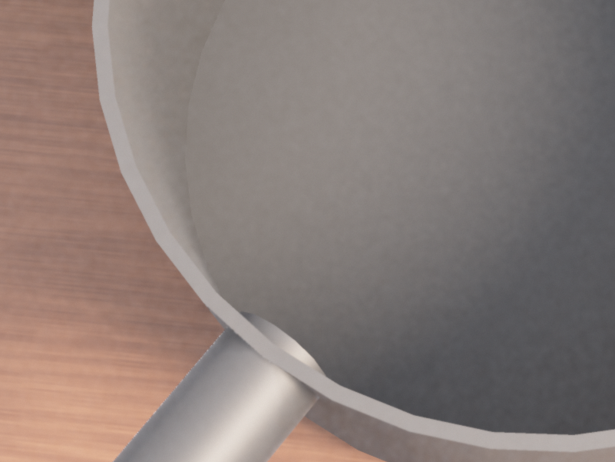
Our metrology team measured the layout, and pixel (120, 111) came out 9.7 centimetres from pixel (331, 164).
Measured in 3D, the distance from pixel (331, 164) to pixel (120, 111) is 9.7 centimetres.
